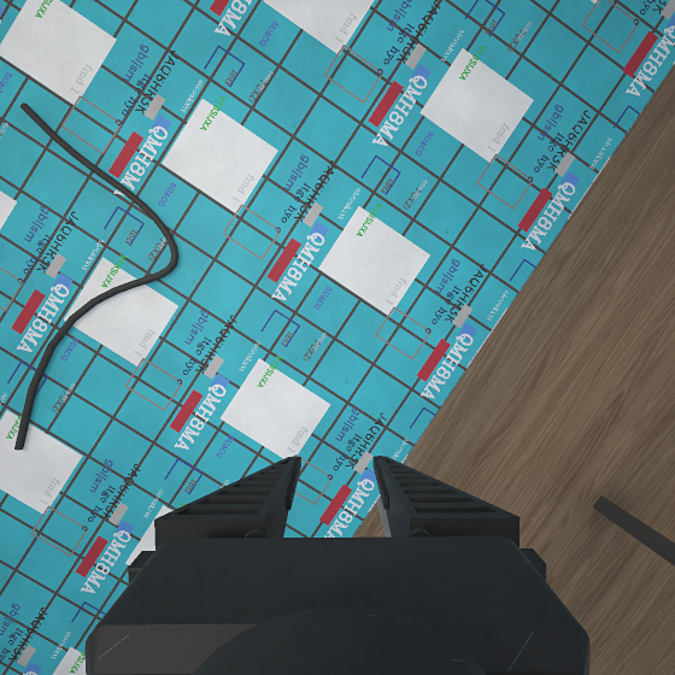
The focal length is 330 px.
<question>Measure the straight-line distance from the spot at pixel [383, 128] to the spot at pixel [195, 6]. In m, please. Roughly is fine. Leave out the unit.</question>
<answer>0.19</answer>
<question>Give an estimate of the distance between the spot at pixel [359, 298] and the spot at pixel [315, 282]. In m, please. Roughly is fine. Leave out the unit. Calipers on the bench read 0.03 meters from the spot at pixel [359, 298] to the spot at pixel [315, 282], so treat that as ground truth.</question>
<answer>0.03</answer>
